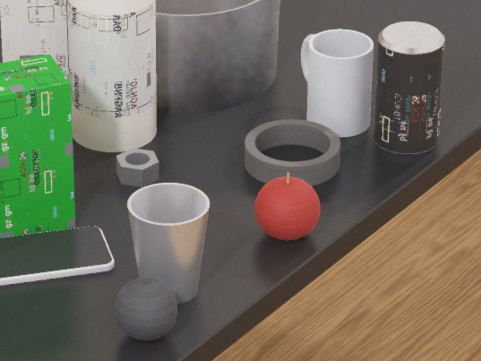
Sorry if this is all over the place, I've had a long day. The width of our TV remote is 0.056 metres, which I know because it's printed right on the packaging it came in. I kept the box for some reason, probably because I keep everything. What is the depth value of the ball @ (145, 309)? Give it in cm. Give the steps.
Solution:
Real size ~ 5.6 cm
Endpoints: (114, 309), (176, 309)
Size in pixels = 176 - 114 = 62 px
Focal length ~ 2410 px
Depth = focal length * real size / size in pixels = 2410 * 5.6 / 62 = 217.7 cm
